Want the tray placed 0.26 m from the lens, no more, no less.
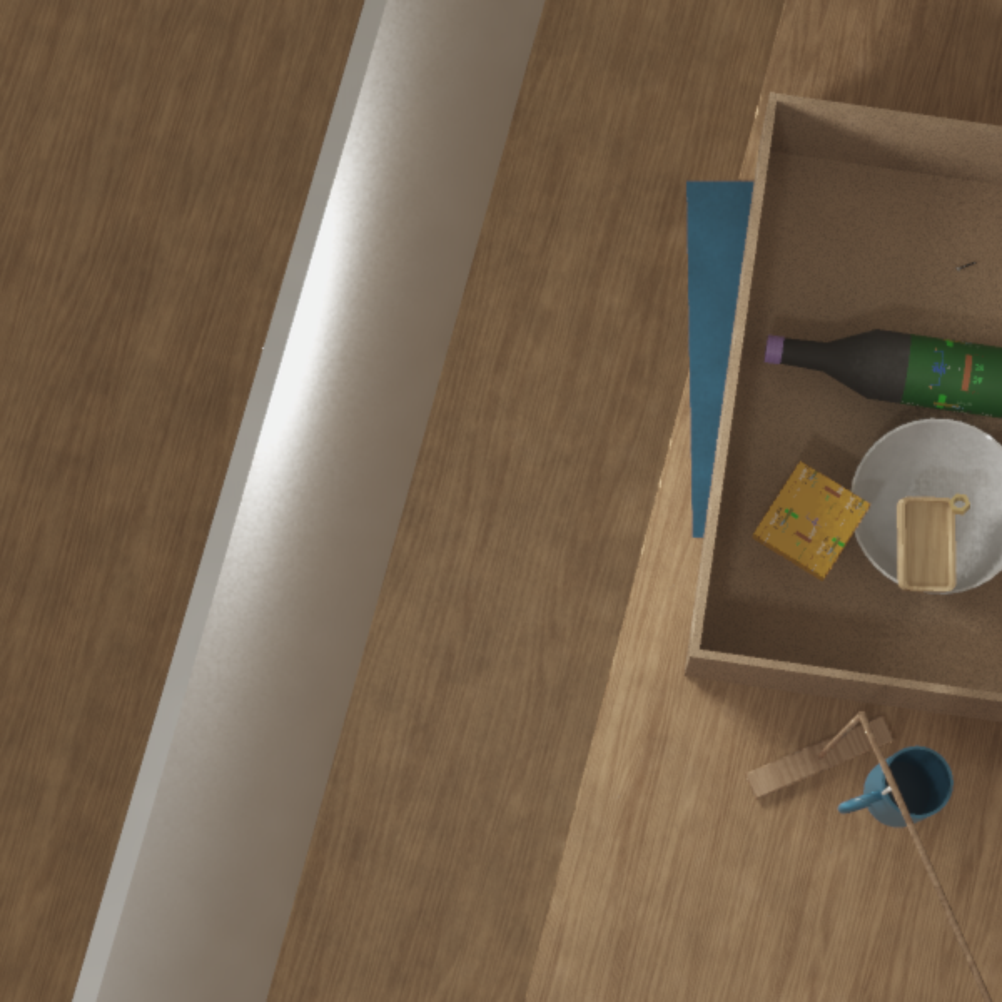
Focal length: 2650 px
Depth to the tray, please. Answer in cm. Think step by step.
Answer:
True size ≈ 6.2 cm
Opposite edges: (897, 544), (954, 544)
Size in pixels = 954 − 897 = 57 px
Depth = focal length × true size / size in pixels = 2650 × 6.2 / 57 = 288.2 cm
